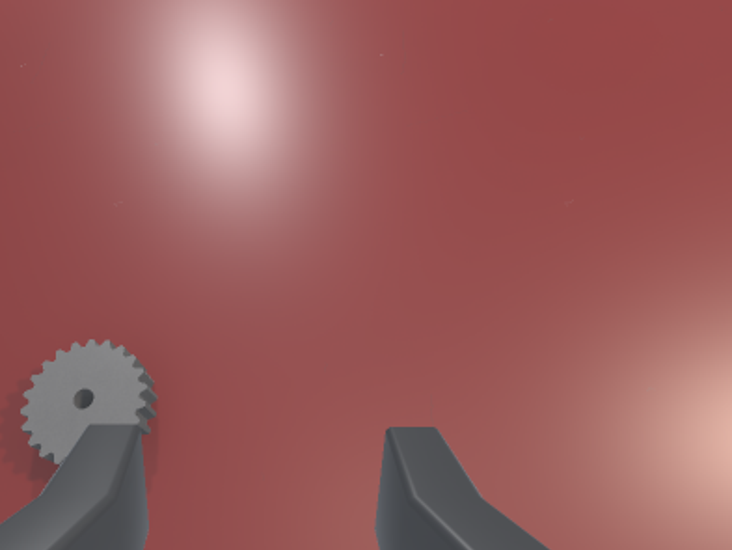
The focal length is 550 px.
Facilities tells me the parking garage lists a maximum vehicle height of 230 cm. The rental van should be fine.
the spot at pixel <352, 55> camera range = 23 cm
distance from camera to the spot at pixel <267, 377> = 16.1 cm
